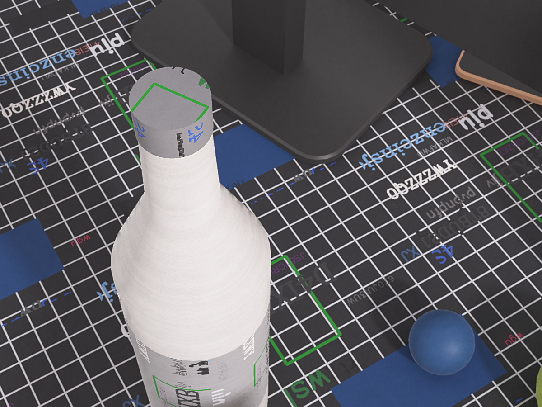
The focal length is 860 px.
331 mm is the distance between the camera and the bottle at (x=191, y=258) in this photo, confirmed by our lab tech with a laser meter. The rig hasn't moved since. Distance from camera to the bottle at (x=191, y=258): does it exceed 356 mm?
no
